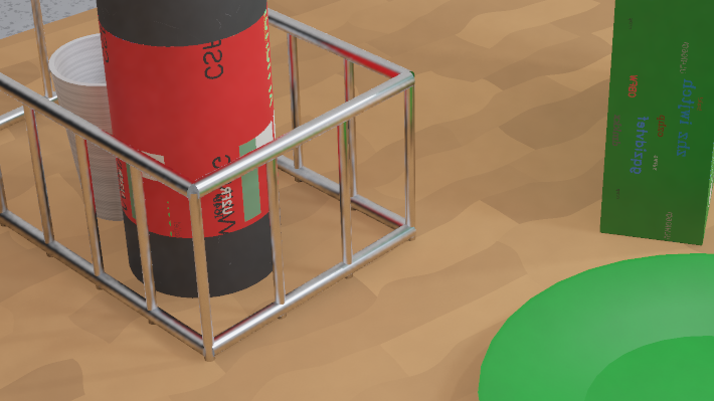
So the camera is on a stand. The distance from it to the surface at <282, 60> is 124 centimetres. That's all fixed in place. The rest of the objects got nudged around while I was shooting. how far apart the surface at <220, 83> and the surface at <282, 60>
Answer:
Straight line: 32.8 centimetres.
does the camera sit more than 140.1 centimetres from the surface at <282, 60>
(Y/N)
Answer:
N
